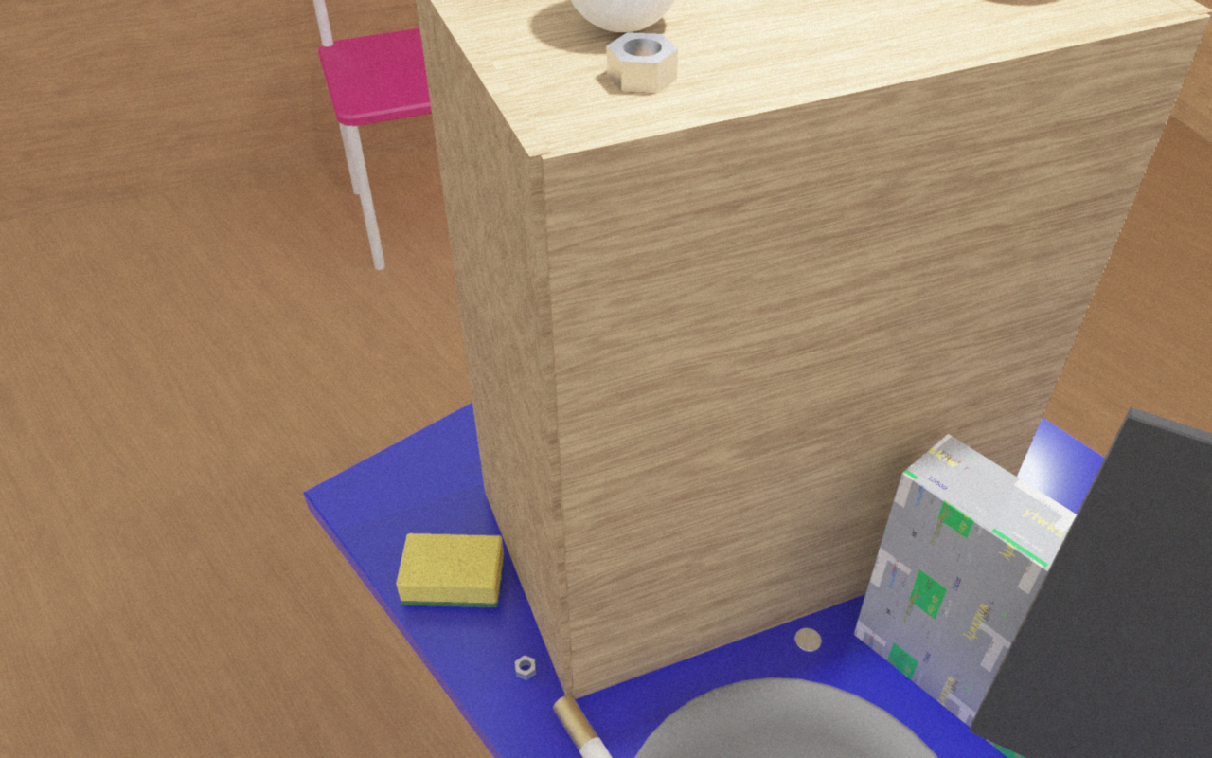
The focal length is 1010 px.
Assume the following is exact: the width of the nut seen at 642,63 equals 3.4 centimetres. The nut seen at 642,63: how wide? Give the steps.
Physical span = 3.4 cm, as given
No estimate is needed, so the answer is 3.4 cm.
